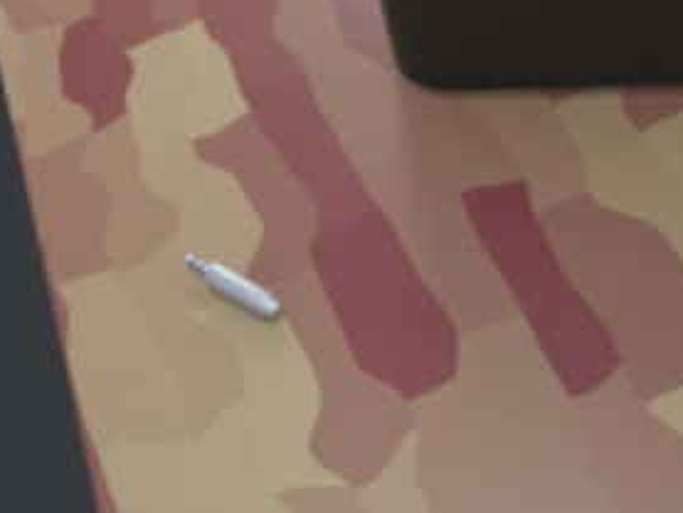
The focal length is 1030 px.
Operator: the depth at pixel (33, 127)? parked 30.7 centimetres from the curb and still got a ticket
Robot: around 43.8 centimetres
